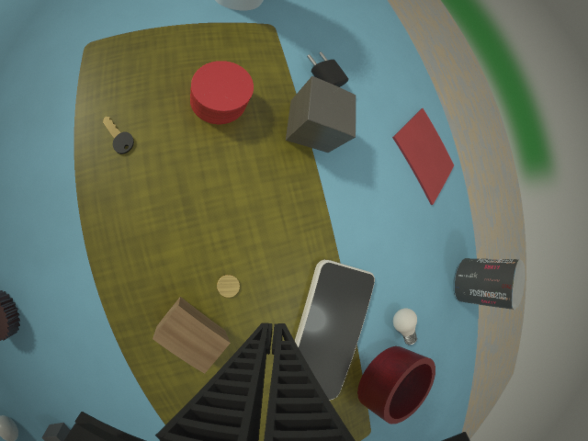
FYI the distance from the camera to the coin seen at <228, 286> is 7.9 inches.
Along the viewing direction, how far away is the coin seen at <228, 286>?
It's 7.9 inches away.
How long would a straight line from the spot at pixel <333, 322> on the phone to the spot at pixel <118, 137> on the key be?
10.8 inches
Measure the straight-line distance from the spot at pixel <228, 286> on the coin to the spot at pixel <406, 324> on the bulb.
I get 8.4 inches.
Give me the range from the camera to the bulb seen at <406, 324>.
Depth: 10 inches.
